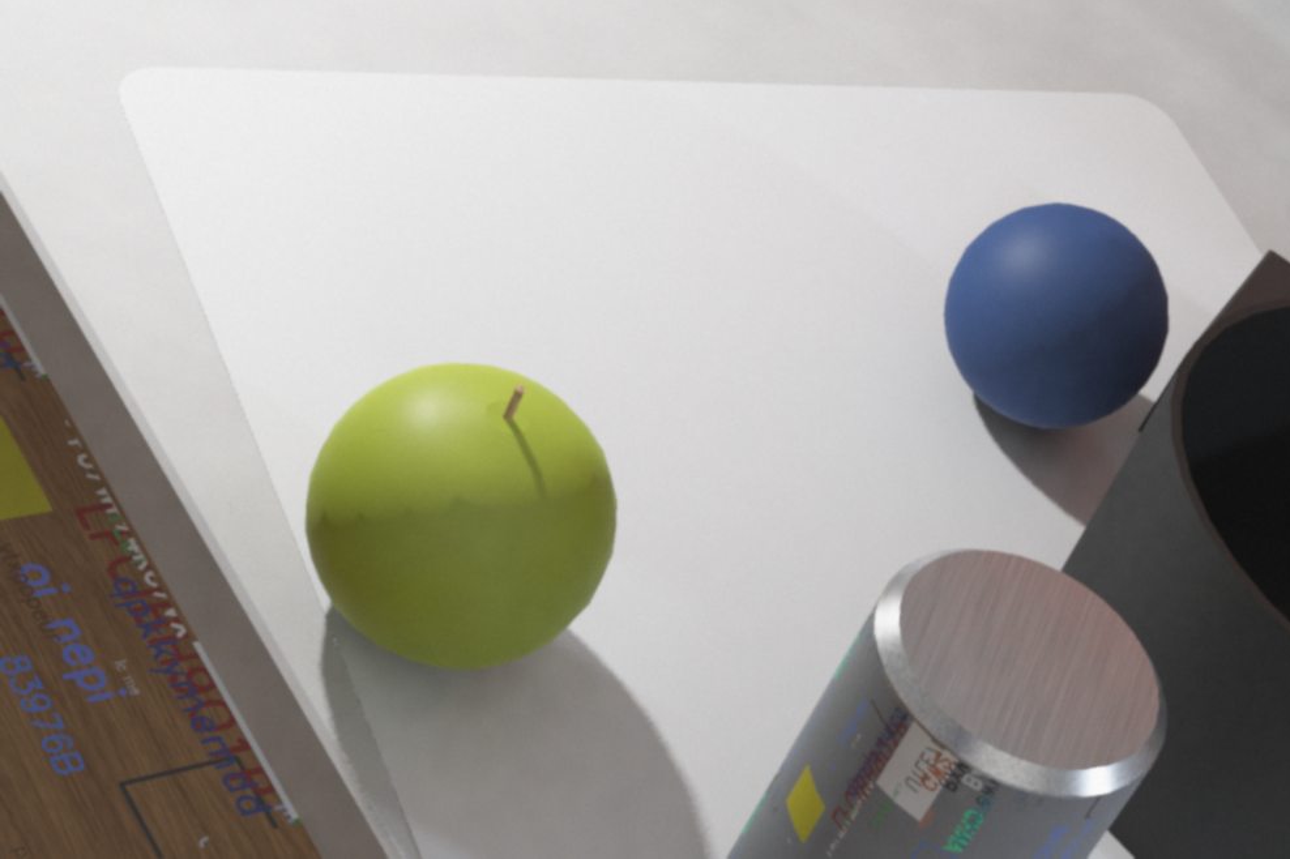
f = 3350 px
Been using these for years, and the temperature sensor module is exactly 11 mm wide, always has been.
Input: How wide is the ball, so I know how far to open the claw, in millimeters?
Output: 66 mm
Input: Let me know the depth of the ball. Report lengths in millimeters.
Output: 971 mm
